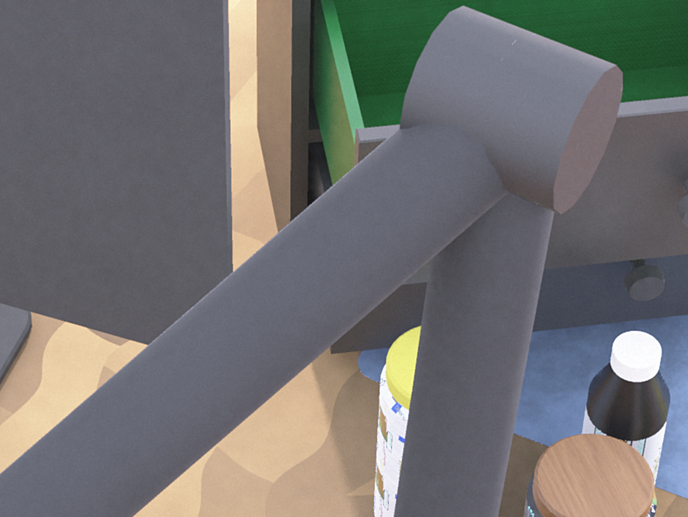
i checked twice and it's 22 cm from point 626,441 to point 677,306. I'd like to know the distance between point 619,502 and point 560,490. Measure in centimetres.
~4 cm
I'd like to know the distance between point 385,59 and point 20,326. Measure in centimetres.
~37 cm
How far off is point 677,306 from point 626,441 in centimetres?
22 cm
